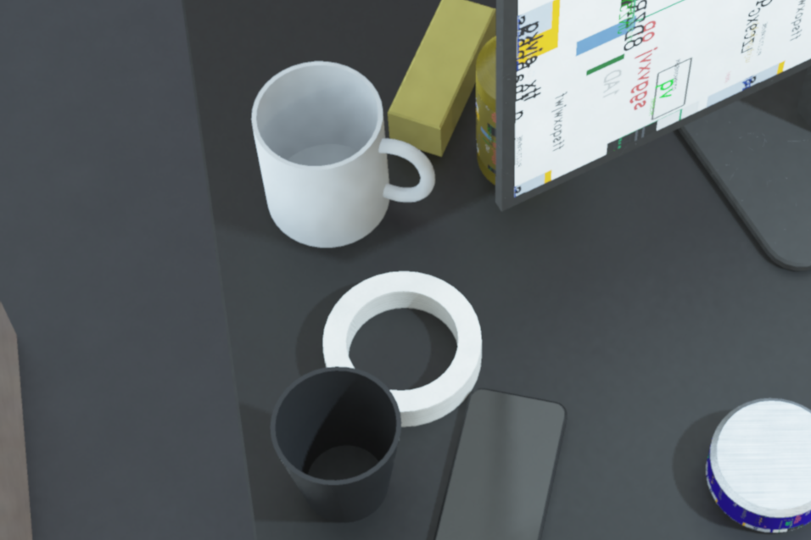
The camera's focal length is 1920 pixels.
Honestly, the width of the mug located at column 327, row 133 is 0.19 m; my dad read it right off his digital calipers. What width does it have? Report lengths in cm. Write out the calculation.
Real span: about 19.0 cm, as given
There's nothing to calculate: the width is 19.0 cm.
